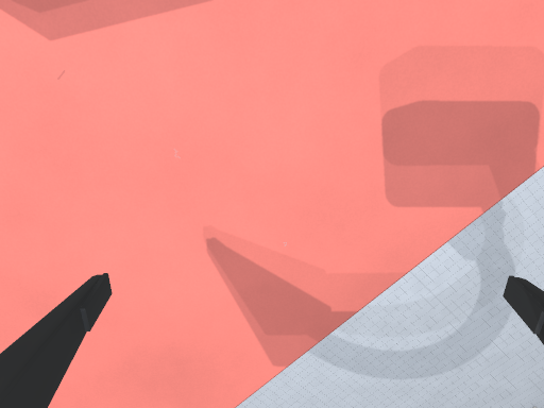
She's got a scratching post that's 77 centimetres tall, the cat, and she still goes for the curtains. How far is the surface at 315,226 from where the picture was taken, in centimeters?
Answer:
16.1
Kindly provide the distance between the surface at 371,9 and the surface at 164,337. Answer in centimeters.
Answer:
15.4
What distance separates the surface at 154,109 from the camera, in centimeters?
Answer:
14.1
